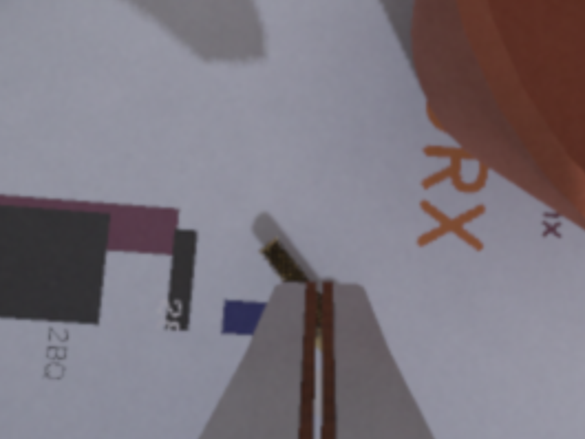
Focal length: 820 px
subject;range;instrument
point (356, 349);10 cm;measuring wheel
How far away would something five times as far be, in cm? 50 cm.
